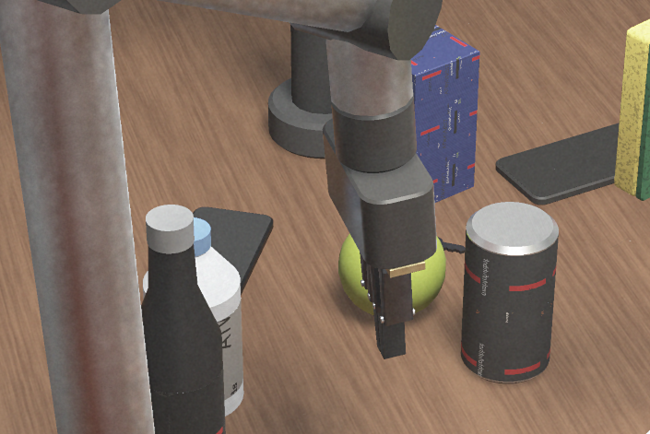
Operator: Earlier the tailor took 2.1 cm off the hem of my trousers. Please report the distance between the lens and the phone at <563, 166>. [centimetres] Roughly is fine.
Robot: 177 cm
